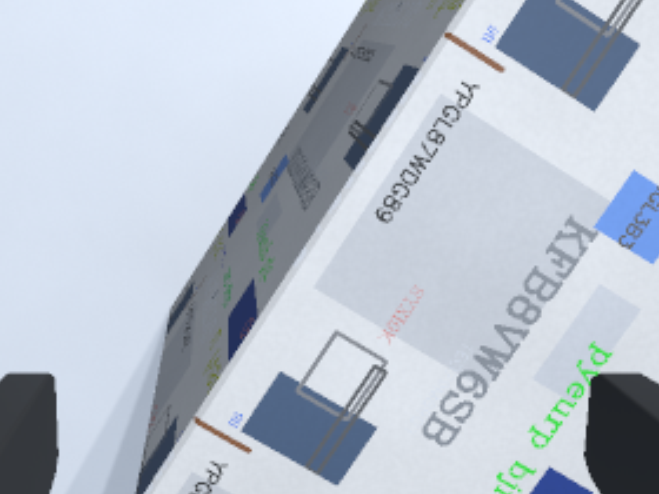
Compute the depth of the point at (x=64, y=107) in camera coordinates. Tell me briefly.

17.4 centimetres.

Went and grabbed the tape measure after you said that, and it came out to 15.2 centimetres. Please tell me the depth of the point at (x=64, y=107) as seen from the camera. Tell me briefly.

The depth is 15.2 centimetres.

